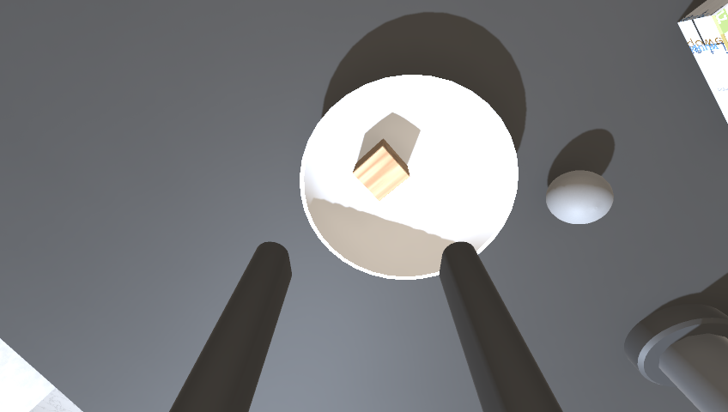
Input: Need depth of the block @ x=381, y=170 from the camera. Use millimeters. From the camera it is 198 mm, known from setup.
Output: That's 198 mm.
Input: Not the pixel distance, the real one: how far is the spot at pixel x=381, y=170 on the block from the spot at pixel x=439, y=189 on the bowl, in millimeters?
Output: 60 mm
